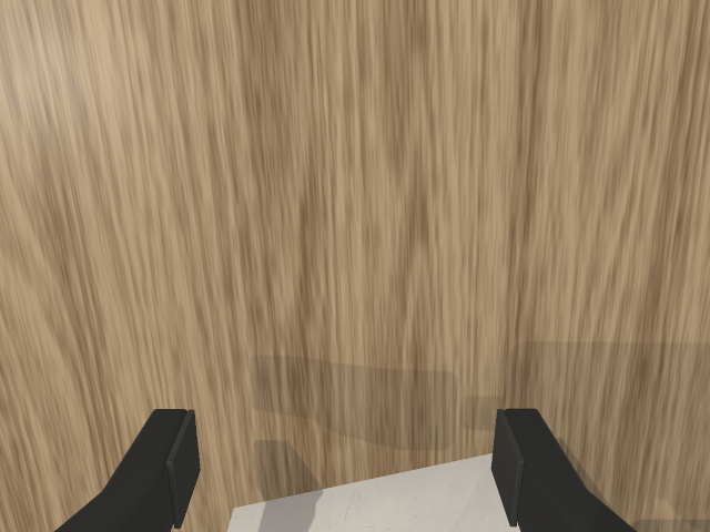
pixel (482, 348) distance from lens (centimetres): 17.4
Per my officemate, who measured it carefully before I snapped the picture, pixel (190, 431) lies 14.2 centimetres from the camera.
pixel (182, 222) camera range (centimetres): 16.3
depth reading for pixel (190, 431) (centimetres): 14.2
